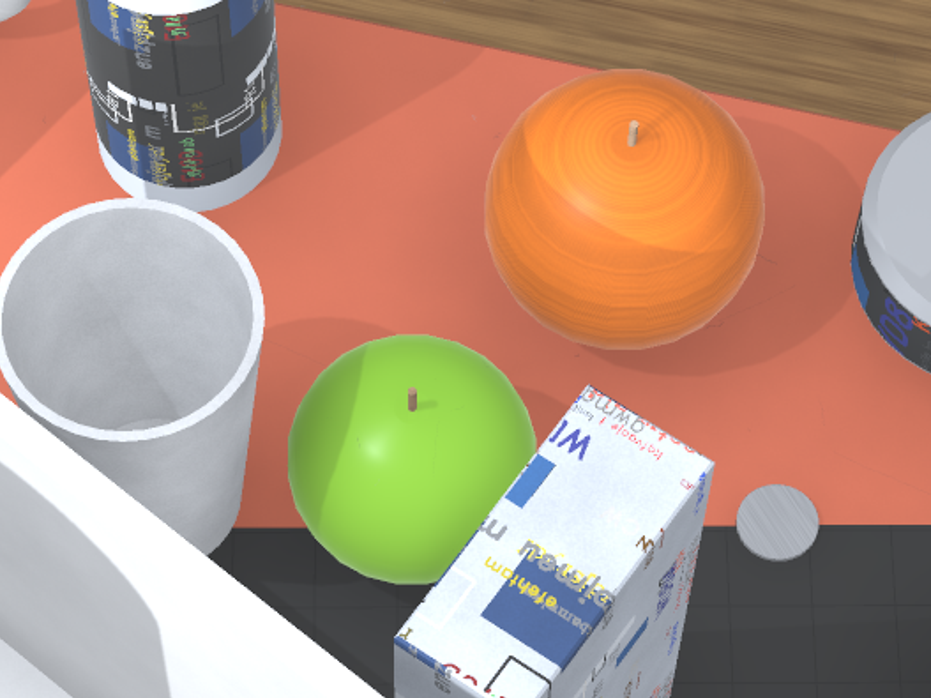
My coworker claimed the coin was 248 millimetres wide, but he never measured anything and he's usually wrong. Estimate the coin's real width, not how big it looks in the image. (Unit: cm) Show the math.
Depth ≈ 101.7 cm
Edge pixels: (741, 504), (813, 540)
Apparent size = √((813 - 741)² + (540 - 504)²) = 80 px
Focal length ≈ 3430 px
Actual size = depth · apparent size / focal length = 101.7 · 80 / 3430 = 2.4 cm
